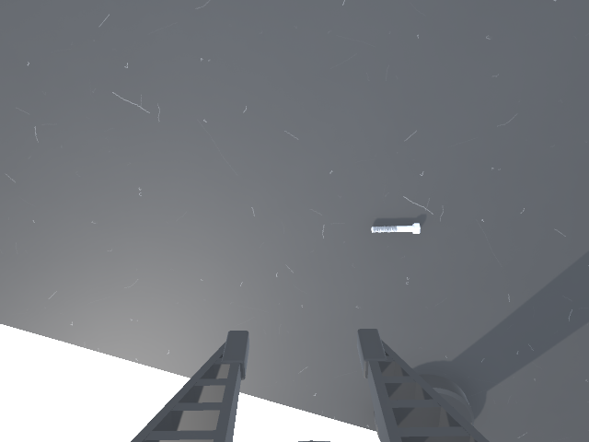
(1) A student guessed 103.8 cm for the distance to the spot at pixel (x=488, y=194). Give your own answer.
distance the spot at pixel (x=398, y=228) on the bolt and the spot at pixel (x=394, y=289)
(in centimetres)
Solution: 5.9 cm.
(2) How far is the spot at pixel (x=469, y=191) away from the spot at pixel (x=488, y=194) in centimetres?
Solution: 1.5 cm.
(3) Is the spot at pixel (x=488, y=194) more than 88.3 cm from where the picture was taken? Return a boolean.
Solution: False
